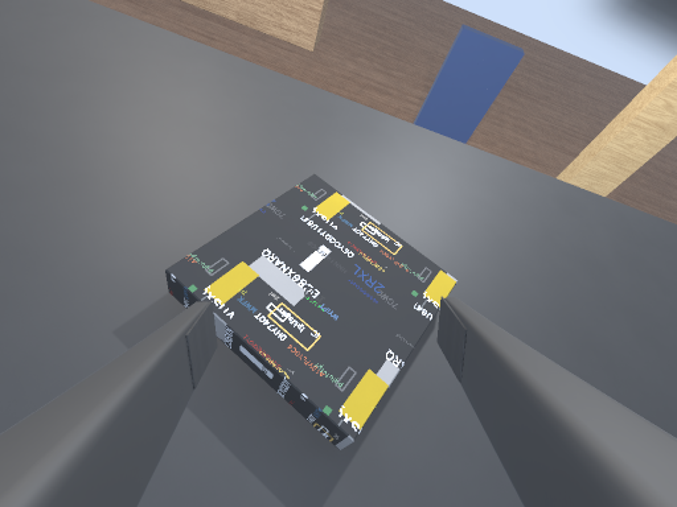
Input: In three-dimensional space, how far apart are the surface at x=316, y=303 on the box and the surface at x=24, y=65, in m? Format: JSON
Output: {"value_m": 0.347}
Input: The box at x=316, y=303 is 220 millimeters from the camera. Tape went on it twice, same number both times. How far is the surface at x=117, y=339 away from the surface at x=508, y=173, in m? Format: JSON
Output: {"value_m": 0.416}
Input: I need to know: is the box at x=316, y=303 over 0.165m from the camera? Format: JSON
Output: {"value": true}
